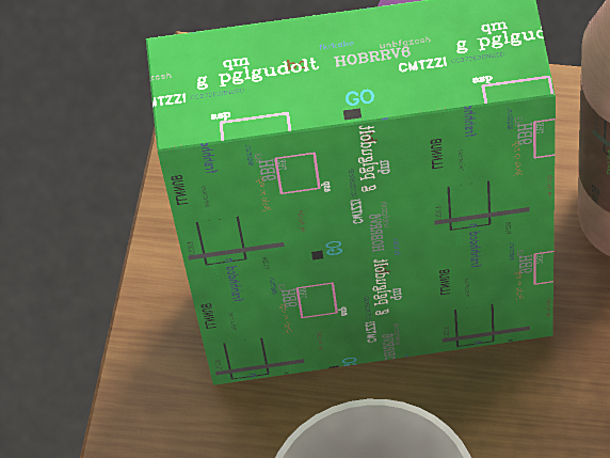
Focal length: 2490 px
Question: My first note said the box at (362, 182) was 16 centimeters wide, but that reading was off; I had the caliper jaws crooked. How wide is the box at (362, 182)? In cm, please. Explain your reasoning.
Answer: Depth ≈ 104.6 cm
Edge pixels: (172, 212), (553, 160)
Span in pixels = √((553 - 172)² + (212 - 160)²) = 385 px
Actual span = depth × span in pixels / focal length = 104.6 × 385 / 2490 = 16.2 cm
